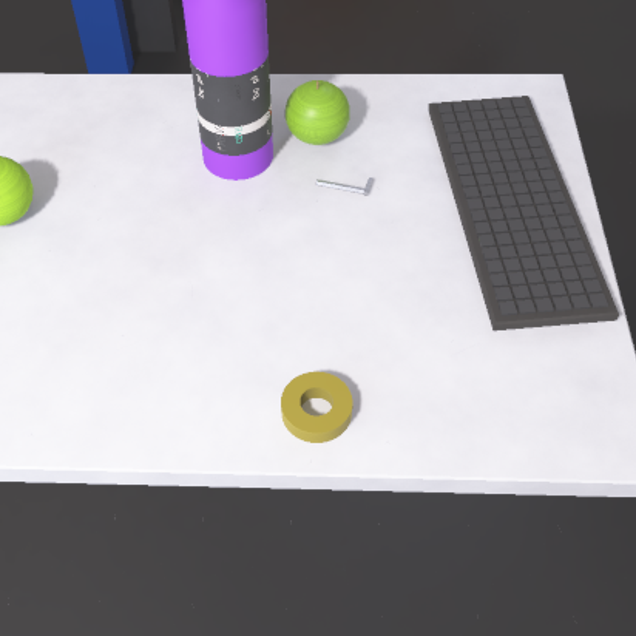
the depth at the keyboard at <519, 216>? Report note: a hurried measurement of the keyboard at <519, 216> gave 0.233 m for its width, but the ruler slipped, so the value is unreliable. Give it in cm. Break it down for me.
Physical span ≈ 13.3 cm
Endpoints: (463, 229), (570, 198)
Apparent span = sqrt((570 - 463)^2 + (229 - 198)^2) = 111 px
Focal length ≈ 900 px
Depth = focal length * physical span / apparent span = 900 * 13.3 / 111 = 107.8 cm
